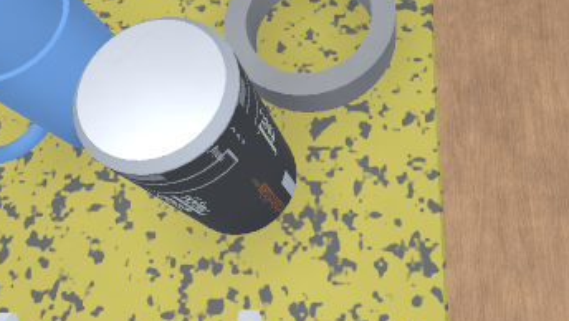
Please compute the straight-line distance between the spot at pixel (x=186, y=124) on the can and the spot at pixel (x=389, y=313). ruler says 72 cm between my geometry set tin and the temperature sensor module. Somewhere around 15 cm.
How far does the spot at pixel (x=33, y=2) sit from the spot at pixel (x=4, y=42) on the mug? It's about 3 cm.
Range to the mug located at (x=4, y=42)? The camera is 31 cm from the mug located at (x=4, y=42).
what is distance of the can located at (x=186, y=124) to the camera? Its depth is about 19 cm.
